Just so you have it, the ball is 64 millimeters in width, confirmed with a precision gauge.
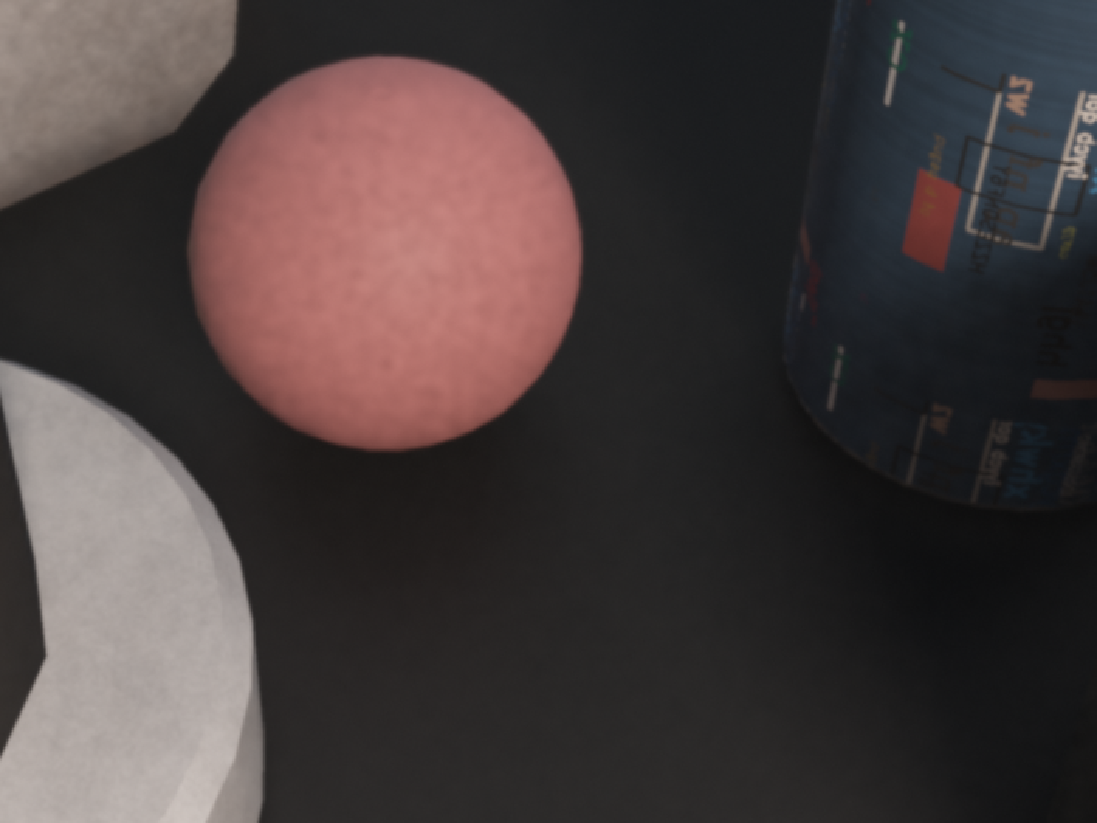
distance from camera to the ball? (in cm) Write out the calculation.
True span = 6.4 cm (your figure)
Opposite edges: (246, 114), (523, 391)
Span in the image = √((523 − 246)² + (391 − 114)²) = 392 px
Focal length ≈ 2050 px
Distance from the camera = focal length × true span / span in the image = 2050 × 6.4 / 392 = 33.5 cm
